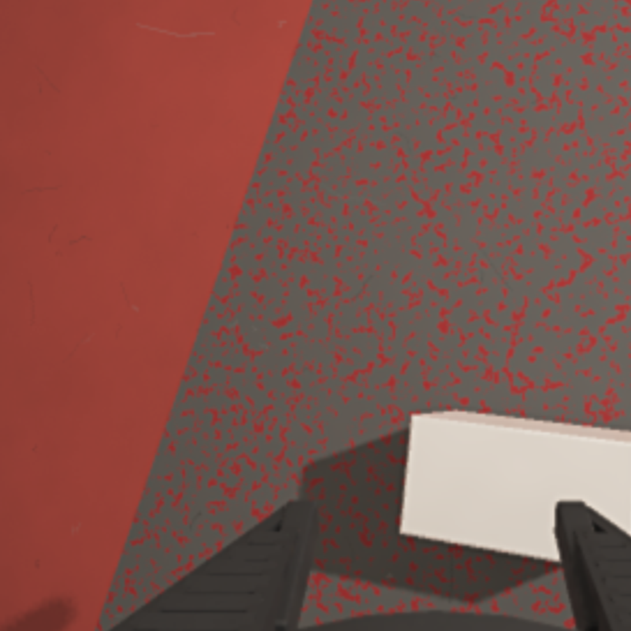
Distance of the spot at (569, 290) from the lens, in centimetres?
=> 24.8 centimeters.
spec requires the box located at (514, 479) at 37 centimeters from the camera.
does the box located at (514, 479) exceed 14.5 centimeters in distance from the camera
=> Yes.
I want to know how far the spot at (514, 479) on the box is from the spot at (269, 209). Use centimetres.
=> 15.8 centimeters.
